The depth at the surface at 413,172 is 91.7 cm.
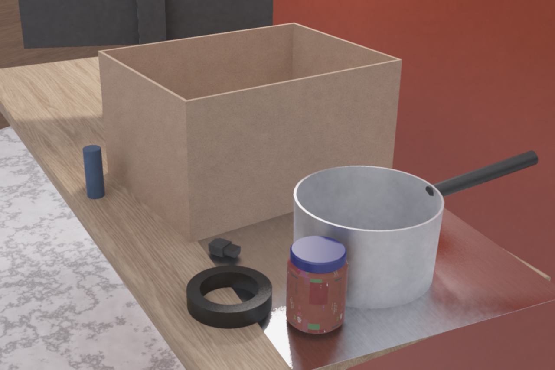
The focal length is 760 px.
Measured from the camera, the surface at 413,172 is 91.7 cm away.
